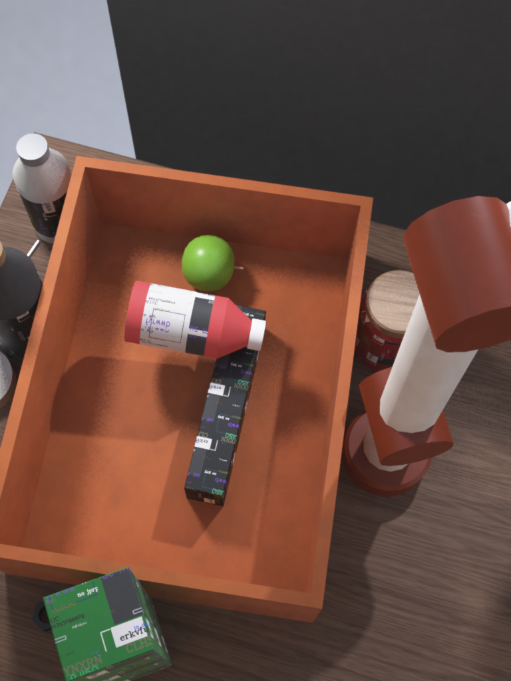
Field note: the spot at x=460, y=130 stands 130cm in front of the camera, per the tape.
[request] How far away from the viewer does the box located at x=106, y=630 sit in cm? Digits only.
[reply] 72
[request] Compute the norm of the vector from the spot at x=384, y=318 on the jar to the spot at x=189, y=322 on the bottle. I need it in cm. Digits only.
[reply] 19
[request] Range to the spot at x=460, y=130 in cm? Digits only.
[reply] 130
